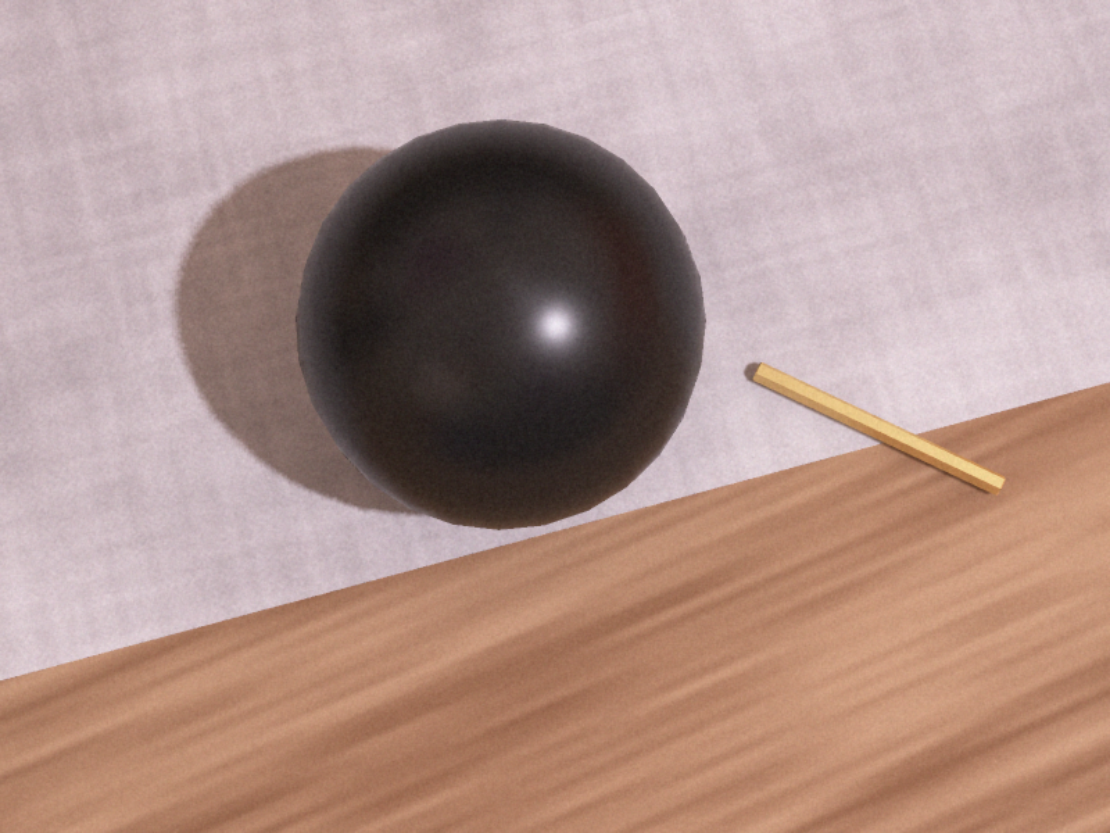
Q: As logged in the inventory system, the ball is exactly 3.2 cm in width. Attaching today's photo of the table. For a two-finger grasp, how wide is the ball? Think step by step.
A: Real size = 3.2 cm, as given
No estimate is needed, so the answer is 3.2 cm.
